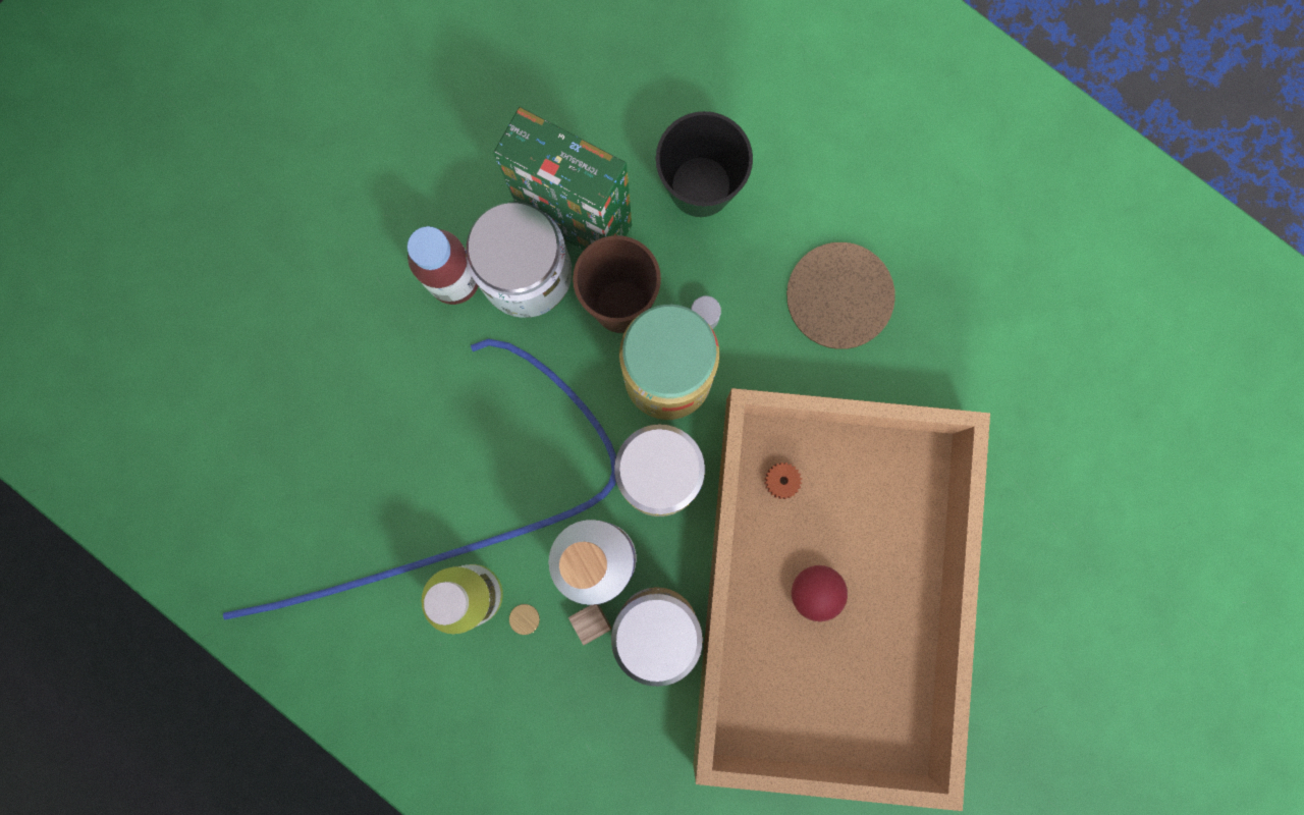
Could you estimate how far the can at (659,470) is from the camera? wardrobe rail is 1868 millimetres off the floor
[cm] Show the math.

Physical size ≈ 6.5 cm
Opposite edges: (628, 438), (690, 500)
Size in pixels = sqrt((690 - 628)^2 + (500 - 438)^2) = 88 px
Focal length ≈ 1240 px
Distance = focal length * physical size / size in pixels = 1240 * 6.5 / 88 = 91.6 cm
